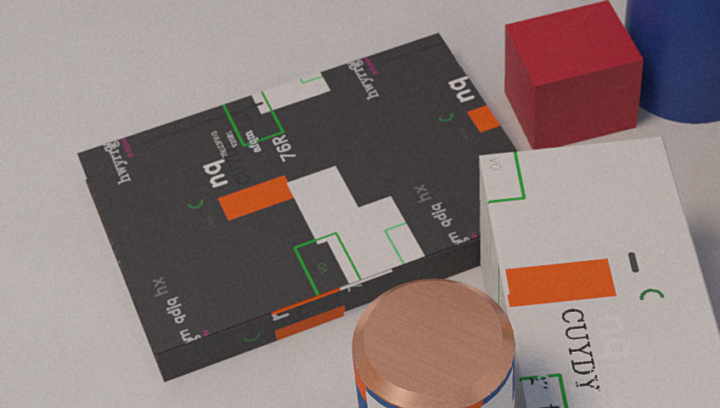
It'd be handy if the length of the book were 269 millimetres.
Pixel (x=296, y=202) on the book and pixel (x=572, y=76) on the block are 138 millimetres apart.
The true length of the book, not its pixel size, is 186 millimetres.
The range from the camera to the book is 685 millimetres.
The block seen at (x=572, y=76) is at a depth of 689 millimetres.
